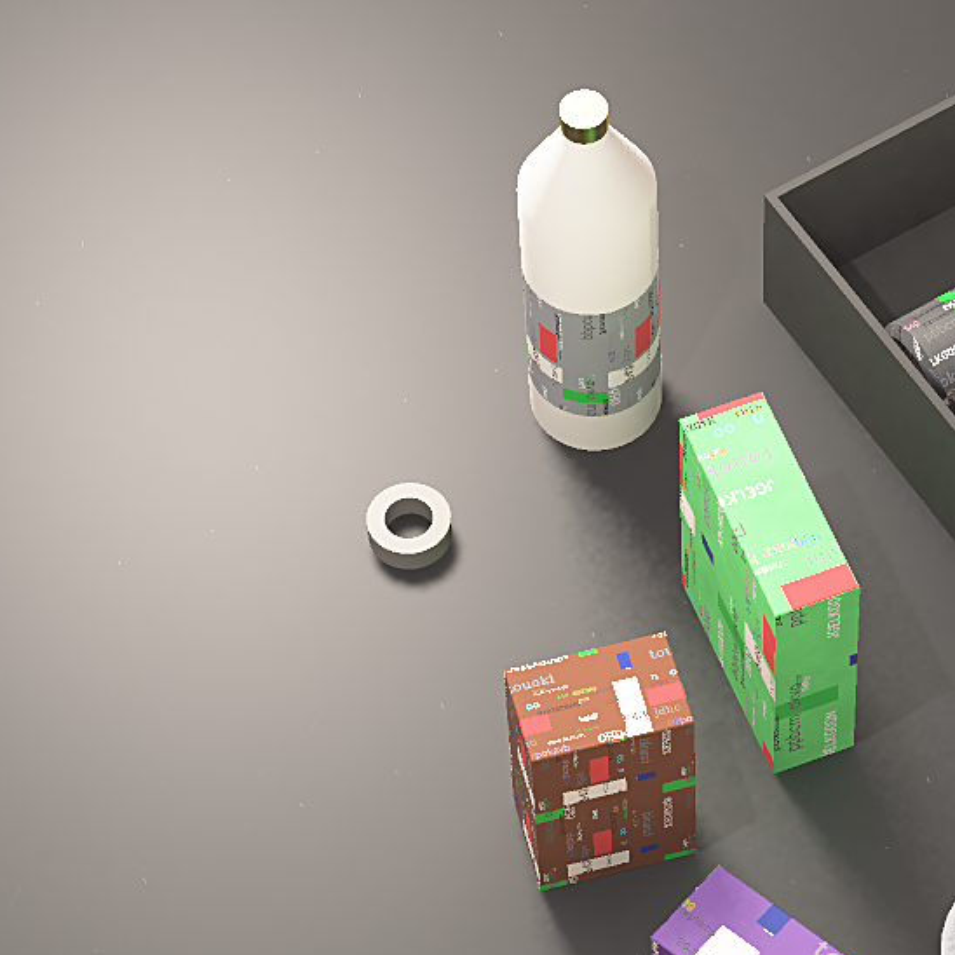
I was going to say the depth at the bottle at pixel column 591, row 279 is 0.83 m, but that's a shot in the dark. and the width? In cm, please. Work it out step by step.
Distance from the camera ≈ 316.0 cm
Edge pixels: (524, 272), (658, 267)
Span in pixels = √((658 − 524)² + (272 − 267)²) = 134 px
Focal length ≈ 4970 px
Real span = distance from the camera × span in pixels ÷ focal length = 316.0 × 134 ÷ 4970 = 8.5 cm
